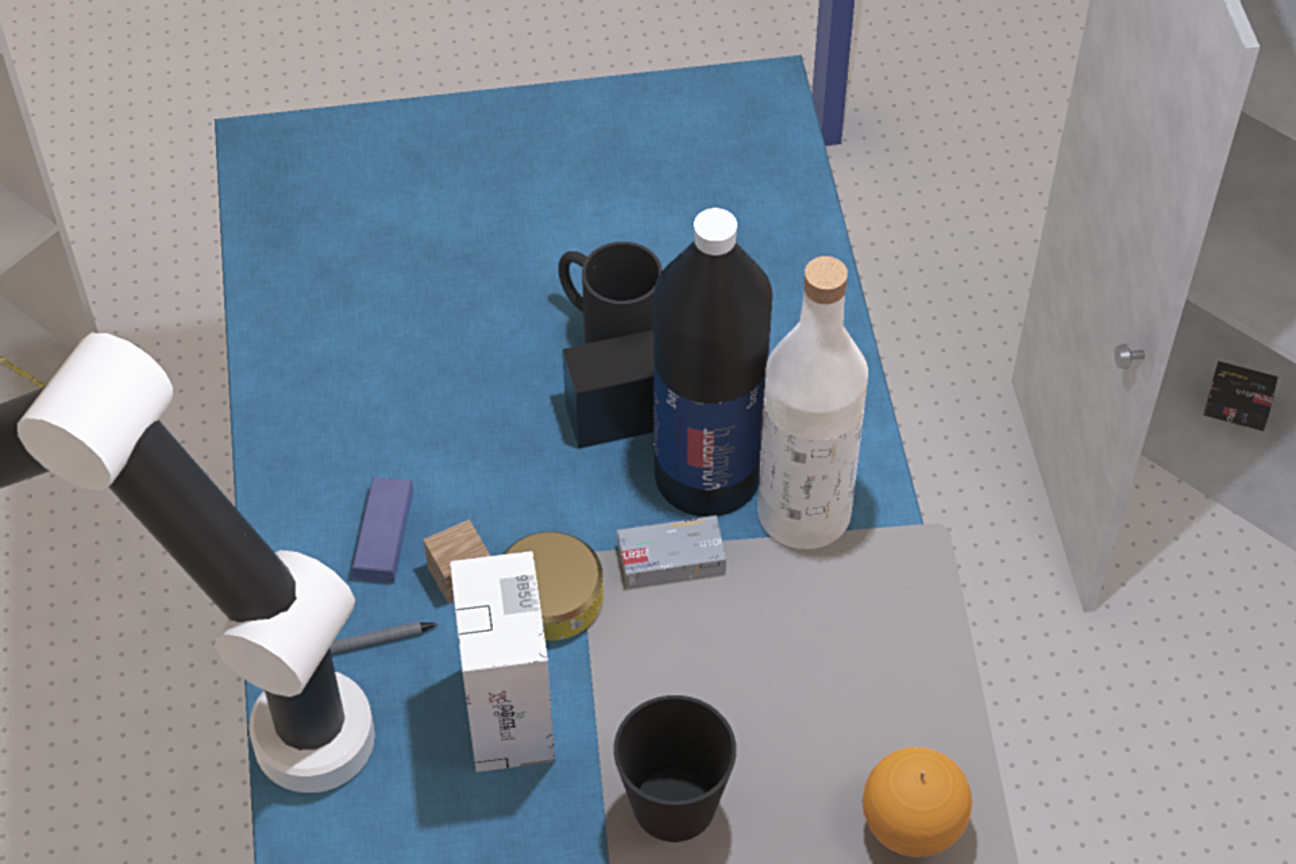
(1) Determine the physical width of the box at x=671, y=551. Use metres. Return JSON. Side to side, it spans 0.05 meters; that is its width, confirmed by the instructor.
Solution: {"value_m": 0.05}
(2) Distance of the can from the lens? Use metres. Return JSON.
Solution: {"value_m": 1.91}
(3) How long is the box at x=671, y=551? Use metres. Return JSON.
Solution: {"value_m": 0.09}
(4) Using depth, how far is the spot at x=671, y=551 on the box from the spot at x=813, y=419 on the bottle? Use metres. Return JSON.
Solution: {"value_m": 0.2}
